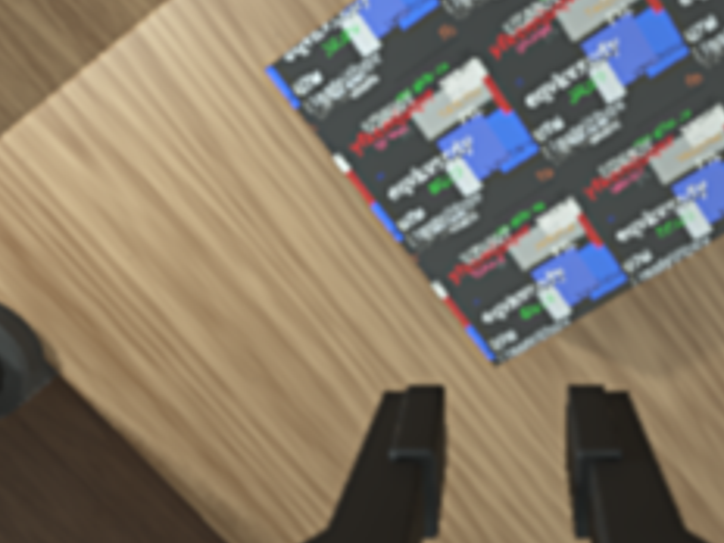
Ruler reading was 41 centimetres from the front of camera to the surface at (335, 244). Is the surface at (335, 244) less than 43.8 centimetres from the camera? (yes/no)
yes

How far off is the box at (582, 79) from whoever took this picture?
28.2 centimetres

